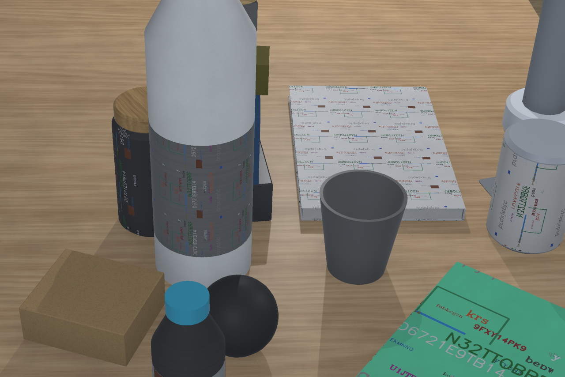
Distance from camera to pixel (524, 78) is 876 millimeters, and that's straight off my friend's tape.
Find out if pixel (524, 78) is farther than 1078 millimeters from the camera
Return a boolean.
false
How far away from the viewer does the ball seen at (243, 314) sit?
That's 558 millimeters.
